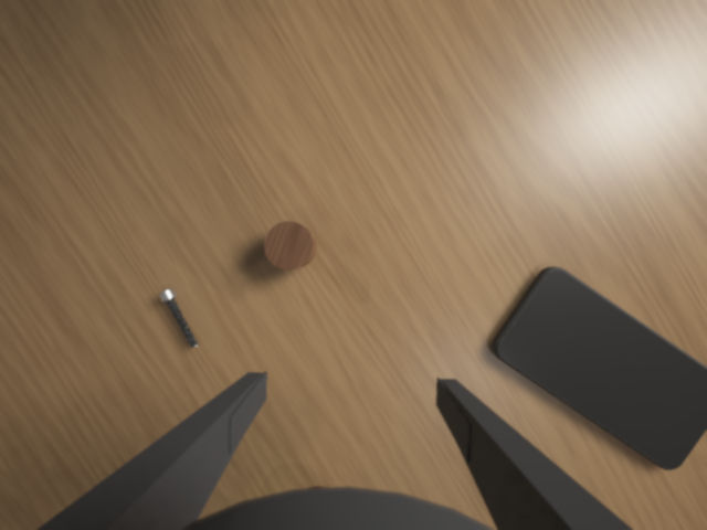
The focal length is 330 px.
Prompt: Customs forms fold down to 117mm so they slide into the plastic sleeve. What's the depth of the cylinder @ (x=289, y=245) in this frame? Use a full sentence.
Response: Along the camera's viewing axis, the cylinder @ (x=289, y=245) is 189mm out.

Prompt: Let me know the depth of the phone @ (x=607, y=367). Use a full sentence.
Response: The camera is separated from the phone @ (x=607, y=367) by 206mm.

